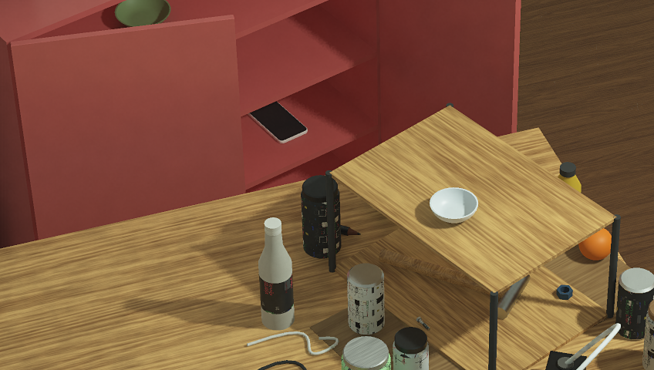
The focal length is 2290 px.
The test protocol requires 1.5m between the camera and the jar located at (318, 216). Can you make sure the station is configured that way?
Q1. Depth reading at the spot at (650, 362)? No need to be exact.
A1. 4m

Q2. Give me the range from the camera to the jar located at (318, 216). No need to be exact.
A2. 4.2m

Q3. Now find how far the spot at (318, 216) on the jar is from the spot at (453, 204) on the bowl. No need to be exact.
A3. 0.3m

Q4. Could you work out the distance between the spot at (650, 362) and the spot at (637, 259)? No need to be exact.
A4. 1.4m

